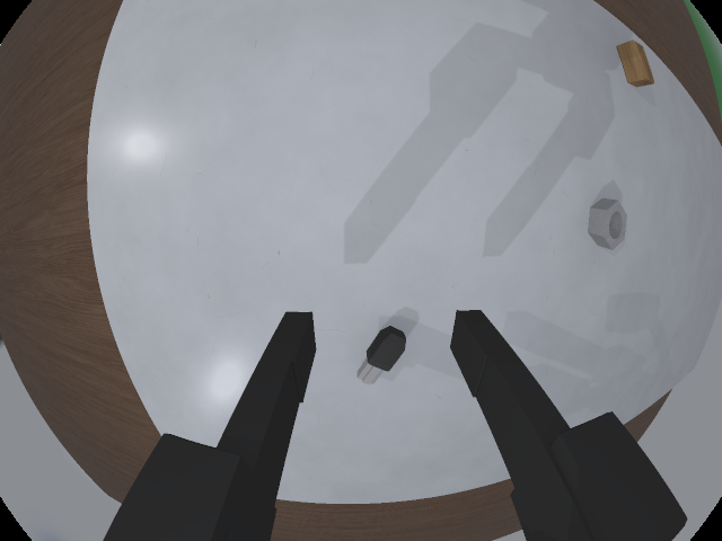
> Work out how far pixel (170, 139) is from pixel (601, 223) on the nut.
0.286 meters
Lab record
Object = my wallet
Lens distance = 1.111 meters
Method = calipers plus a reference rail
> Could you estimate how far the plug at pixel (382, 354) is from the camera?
0.145 meters
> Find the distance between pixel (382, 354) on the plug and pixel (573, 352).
0.182 meters
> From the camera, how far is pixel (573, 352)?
0.175 meters
